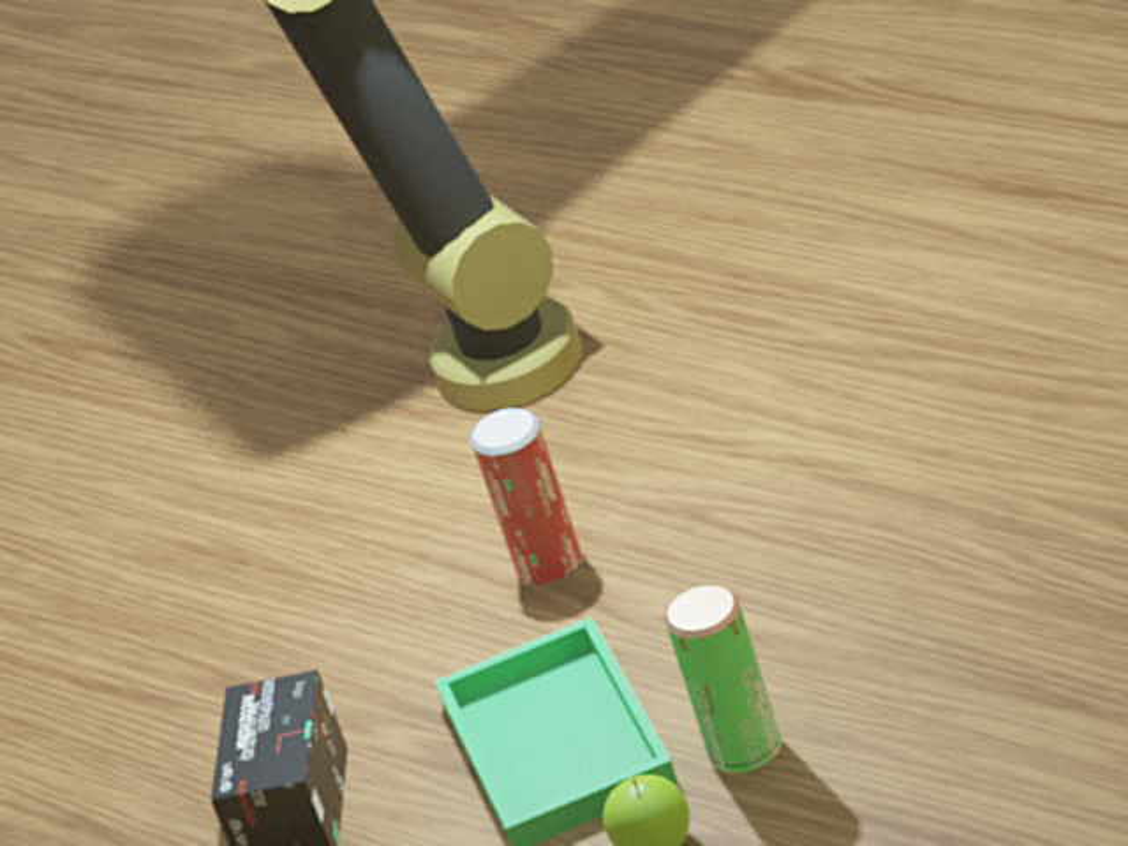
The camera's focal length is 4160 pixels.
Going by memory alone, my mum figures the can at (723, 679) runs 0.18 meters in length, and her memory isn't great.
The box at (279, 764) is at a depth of 2.93 meters.
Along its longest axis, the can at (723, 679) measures 0.14 meters.
